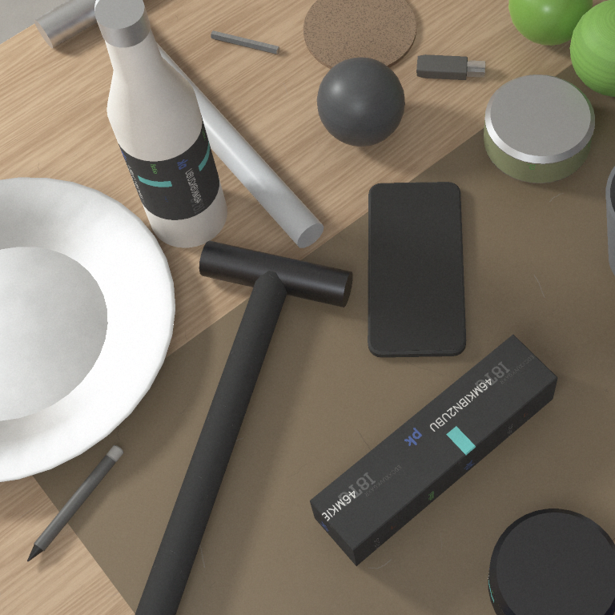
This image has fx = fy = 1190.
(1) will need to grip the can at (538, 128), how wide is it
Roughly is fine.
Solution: approximately 0.08 m
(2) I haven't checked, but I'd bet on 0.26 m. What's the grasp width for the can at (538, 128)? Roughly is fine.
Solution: approximately 0.08 m
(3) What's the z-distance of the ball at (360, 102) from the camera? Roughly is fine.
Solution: approximately 0.89 m
